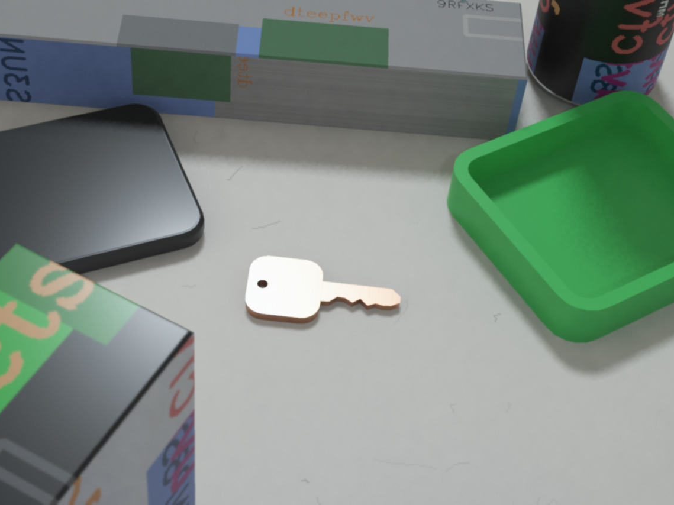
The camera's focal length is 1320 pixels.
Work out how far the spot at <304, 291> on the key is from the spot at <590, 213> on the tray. ~11.2 cm
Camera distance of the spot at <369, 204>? ~47.9 cm
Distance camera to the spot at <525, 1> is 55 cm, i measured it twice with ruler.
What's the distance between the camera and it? 55 cm
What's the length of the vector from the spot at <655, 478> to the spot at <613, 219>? ~10.4 cm
